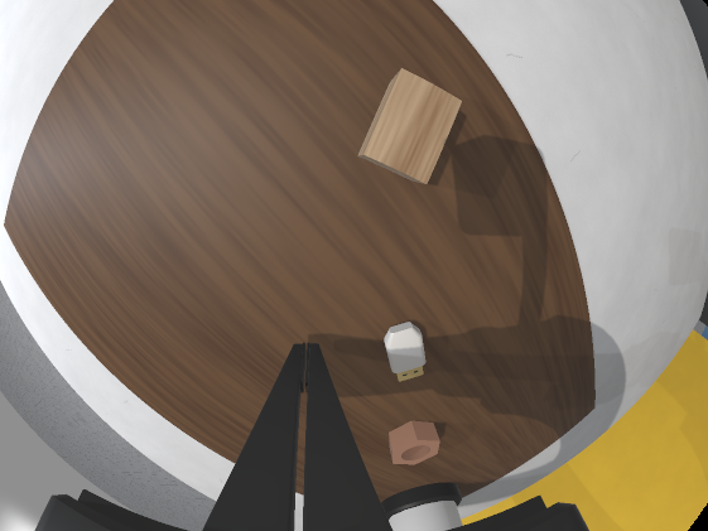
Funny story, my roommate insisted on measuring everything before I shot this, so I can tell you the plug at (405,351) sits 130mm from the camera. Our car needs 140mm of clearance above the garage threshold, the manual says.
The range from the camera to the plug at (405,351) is 130mm.
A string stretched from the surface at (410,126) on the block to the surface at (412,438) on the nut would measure 172mm.
